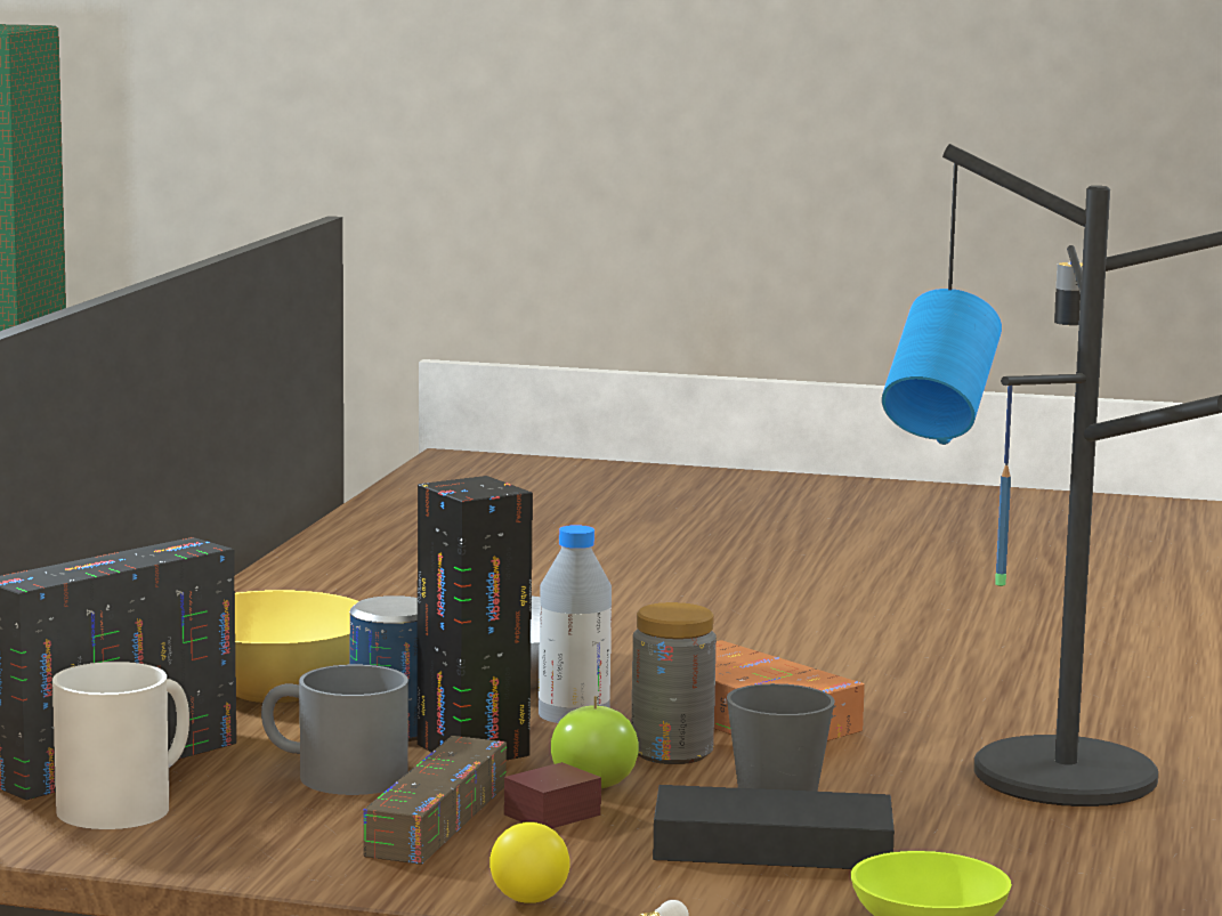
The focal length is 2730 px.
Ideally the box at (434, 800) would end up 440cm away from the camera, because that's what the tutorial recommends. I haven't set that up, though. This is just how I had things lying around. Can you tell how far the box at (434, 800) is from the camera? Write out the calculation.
Real size ≈ 6.0 cm
Endpoints: (410, 770), (459, 828)
Size in pixels = √((459 − 410)² + (828 − 770)²) = 76 px
Distance from the camera = focal length × real size ÷ size in pixels = 2730 × 6.0 ÷ 76 = 215.5 cm
